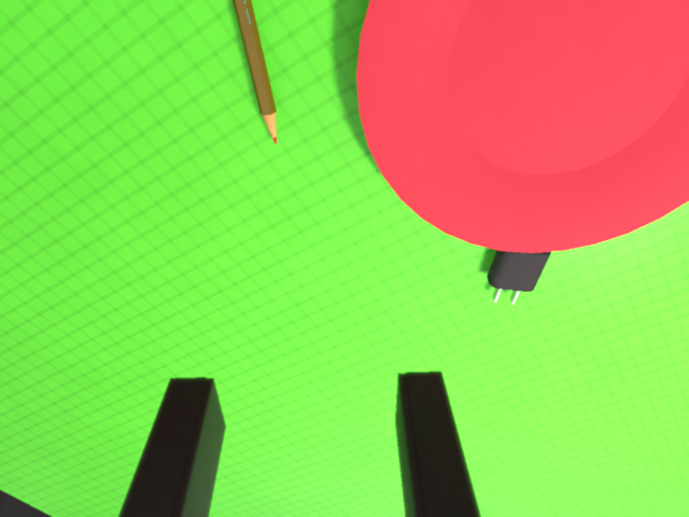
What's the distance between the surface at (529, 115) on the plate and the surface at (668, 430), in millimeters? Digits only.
352
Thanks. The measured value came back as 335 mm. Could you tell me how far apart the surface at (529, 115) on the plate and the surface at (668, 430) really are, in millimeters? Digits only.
335
